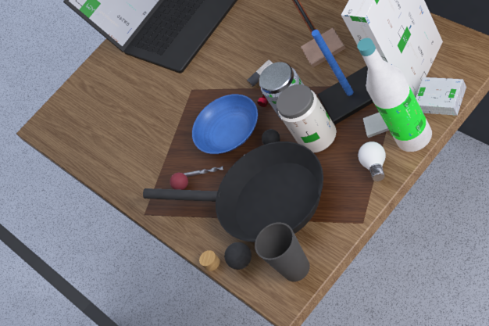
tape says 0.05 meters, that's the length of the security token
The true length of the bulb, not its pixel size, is 0.07 meters.
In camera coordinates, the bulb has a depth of 2.13 meters.
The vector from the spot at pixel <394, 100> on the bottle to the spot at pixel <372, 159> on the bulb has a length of 0.15 meters.
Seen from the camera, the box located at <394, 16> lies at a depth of 2.11 meters.
